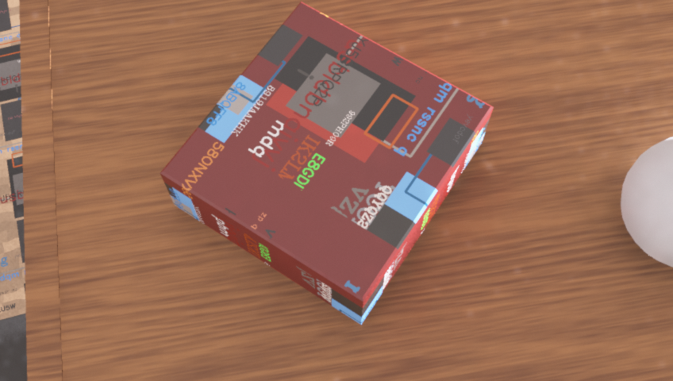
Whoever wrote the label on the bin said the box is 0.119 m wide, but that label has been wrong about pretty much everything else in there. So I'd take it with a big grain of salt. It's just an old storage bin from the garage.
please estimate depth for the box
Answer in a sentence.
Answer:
I'd estimate 0.267 m.
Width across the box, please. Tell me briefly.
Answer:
Just about 0.078 m.
